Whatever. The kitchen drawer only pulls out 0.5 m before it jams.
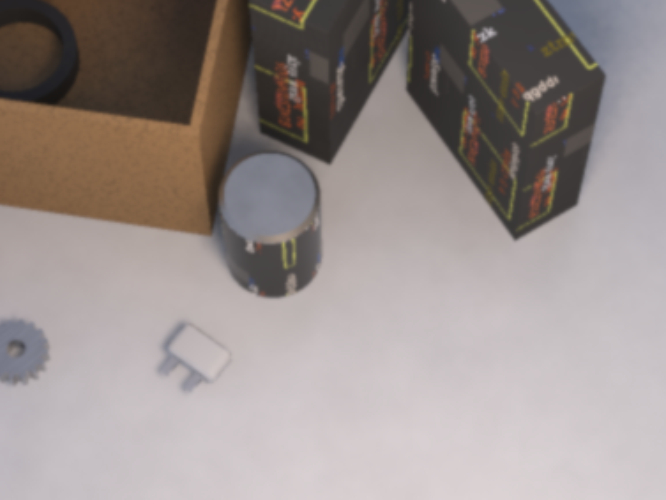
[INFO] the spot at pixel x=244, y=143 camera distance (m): 1.71
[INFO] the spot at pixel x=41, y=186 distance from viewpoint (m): 1.64
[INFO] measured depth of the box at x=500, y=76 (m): 1.51
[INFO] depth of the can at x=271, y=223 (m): 1.56
